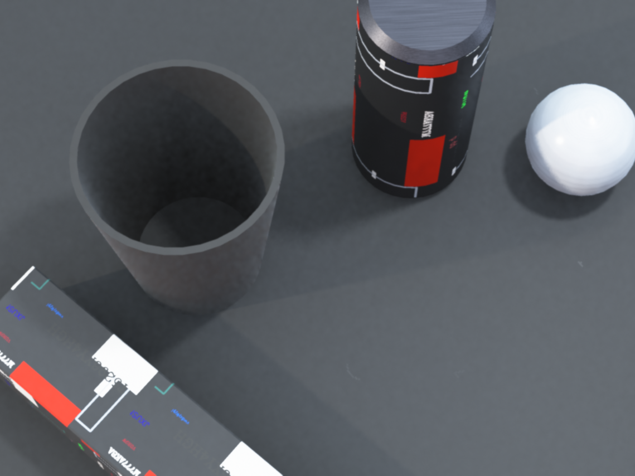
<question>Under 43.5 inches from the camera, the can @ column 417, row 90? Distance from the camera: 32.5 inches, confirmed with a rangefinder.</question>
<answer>yes</answer>
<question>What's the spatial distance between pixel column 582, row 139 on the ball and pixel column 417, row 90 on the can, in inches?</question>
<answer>5.3 inches</answer>
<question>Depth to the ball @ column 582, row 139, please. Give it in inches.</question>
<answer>35.8 inches</answer>
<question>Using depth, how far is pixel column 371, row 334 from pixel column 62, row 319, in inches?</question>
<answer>7.3 inches</answer>
